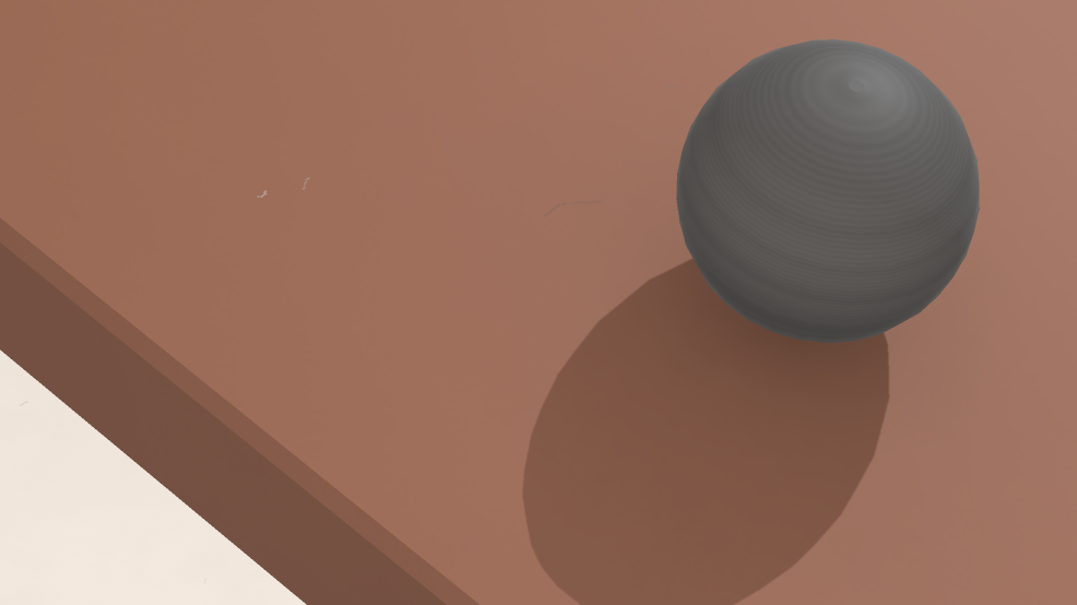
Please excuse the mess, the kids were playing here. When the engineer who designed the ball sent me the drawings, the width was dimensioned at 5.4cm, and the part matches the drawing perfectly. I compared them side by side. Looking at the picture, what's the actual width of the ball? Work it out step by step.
Real size ≈ 5.4 cm (from the question)
There's nothing to calculate: the width is 5.4 cm.
